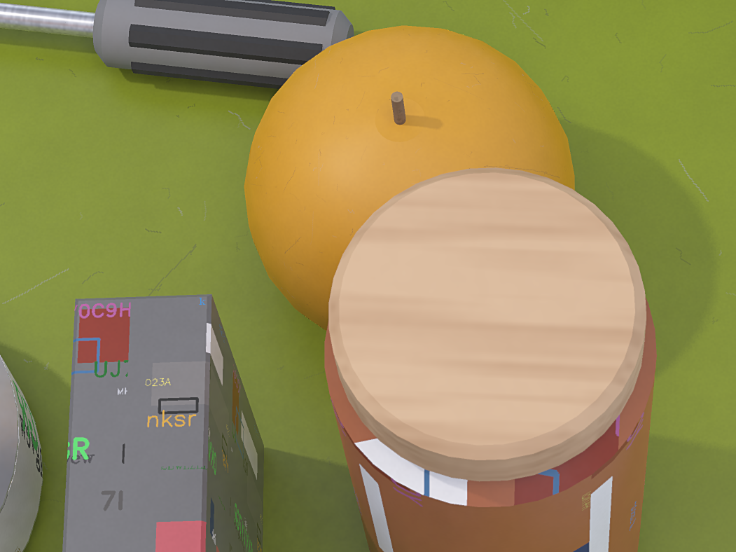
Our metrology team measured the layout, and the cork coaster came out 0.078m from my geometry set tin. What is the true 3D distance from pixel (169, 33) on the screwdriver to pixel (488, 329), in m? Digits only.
0.186

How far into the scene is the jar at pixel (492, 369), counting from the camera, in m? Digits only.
0.402

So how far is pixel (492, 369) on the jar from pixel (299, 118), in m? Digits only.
0.119

